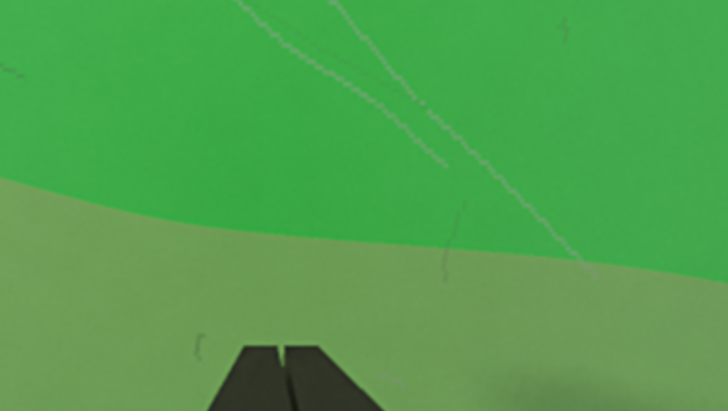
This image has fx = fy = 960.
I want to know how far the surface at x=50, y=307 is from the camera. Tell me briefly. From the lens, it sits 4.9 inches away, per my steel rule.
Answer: 4.9 inches.
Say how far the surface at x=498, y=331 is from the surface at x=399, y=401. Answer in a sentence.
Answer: I get 0.6 inches.
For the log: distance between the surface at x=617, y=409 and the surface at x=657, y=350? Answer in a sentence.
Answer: It comes to 0.4 inches.
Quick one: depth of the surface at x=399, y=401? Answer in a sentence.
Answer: The depth is 5.3 inches.
